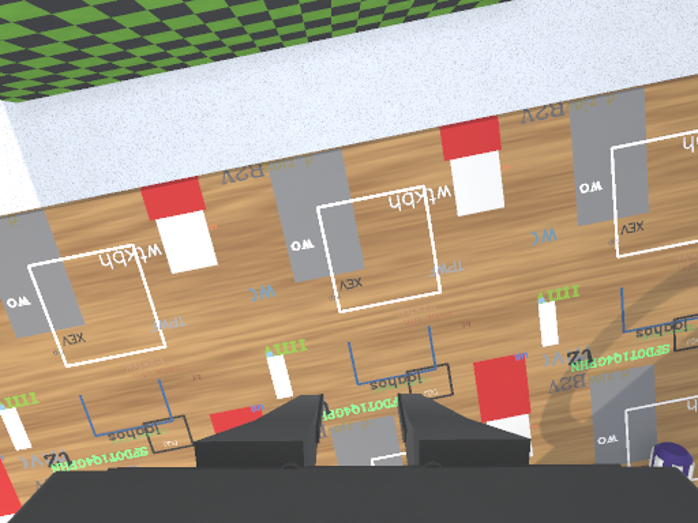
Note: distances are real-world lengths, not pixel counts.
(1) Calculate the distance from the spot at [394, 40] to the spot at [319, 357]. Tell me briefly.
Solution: Looks like 1039 mm.
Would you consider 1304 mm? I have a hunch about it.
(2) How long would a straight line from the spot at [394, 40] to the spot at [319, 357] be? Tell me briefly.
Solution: Close to 1039 mm.
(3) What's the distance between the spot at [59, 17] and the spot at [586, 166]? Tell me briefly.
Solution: Somewhere around 762 mm.
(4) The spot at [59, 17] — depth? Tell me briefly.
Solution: About 661 mm from the camera.
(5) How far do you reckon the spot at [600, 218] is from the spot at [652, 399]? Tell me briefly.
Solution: Close to 124 mm.
